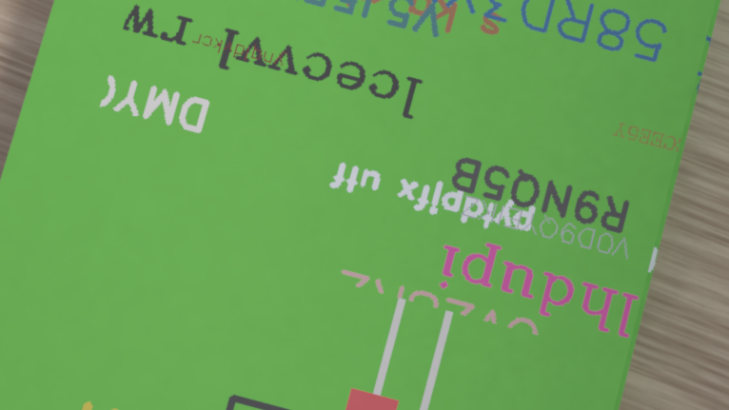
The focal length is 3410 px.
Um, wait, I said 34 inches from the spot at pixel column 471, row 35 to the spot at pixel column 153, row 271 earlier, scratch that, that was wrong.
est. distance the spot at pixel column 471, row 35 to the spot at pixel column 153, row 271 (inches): 3
